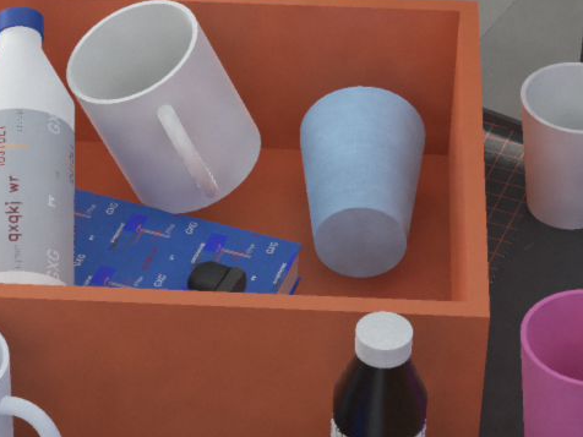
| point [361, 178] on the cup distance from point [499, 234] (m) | 0.12 |
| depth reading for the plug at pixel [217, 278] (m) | 1.61 |
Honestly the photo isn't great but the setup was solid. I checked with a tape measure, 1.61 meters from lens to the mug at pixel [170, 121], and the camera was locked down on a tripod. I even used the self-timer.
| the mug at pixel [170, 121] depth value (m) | 1.61 |
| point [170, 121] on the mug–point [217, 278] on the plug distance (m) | 0.1 |
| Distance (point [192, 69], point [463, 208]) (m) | 0.19 |
